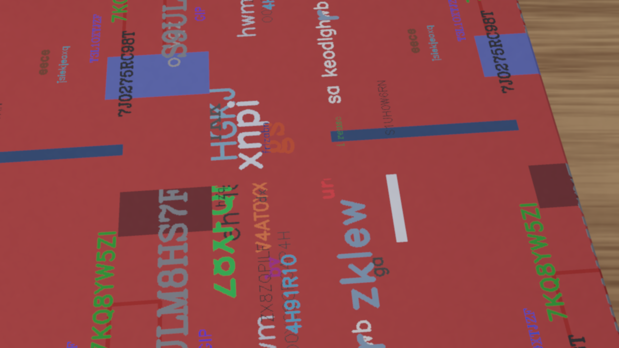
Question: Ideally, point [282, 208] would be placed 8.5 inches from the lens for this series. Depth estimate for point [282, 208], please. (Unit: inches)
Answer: 8.6

